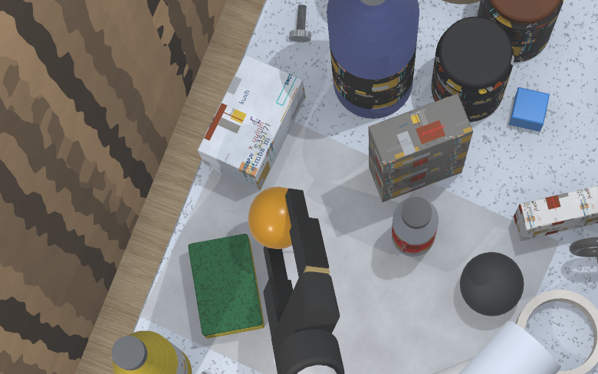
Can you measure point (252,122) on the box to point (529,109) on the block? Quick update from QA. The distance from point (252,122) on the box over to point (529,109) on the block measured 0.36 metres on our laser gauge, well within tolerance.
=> 0.36 metres
